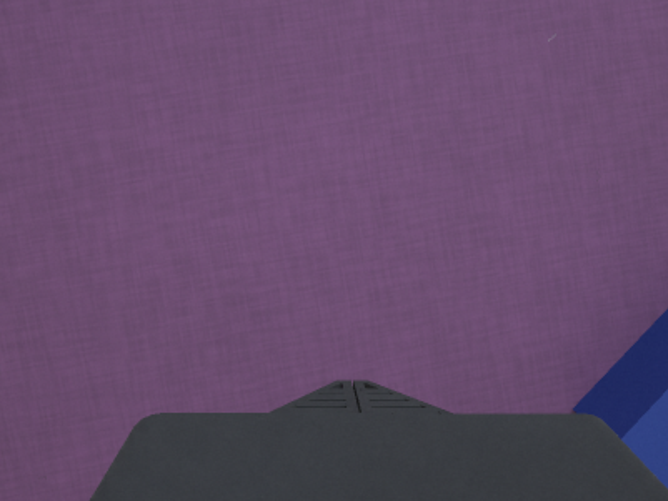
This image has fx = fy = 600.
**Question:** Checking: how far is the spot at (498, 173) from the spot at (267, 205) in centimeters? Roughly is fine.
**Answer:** I'd say 9 cm.

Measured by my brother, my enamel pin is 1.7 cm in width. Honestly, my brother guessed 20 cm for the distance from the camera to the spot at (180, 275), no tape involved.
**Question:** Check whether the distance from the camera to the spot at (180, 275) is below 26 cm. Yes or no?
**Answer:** Yes.

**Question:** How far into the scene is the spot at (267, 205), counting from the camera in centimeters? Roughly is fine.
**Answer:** Around 22 cm.

